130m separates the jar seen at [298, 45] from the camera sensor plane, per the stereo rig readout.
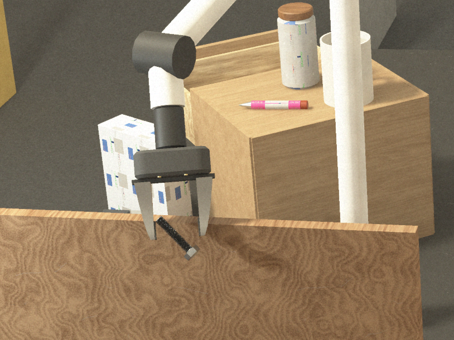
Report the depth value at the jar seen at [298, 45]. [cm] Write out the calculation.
130m can't be right, so I'll go by the picture.
Real span ≈ 6.5 cm
Edge pixels: (279, 47), (317, 44)
Span in pixels = sqrt((317 - 279)^2 + (47 - 44)^2) = 38 px
Focal length ≈ 1580 px
Depth = focal length * real span / span in pixels = 1580 * 6.5 / 38 = 270.3 cm
